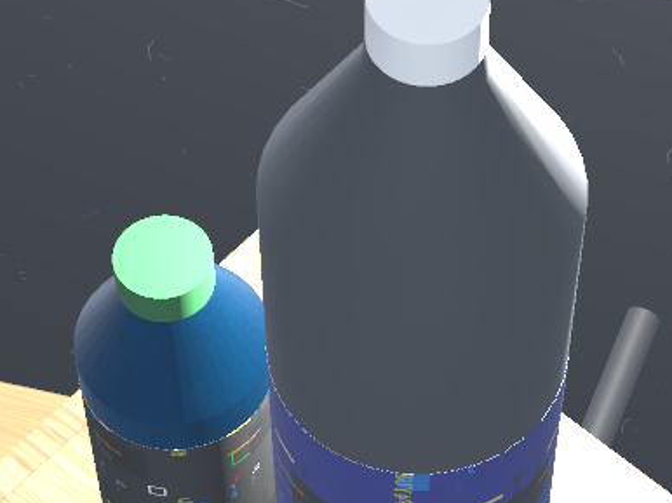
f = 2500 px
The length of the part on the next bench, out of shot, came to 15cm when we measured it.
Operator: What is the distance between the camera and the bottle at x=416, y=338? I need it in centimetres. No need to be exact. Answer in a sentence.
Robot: The camera is separated from the bottle at x=416, y=338 by 64cm.
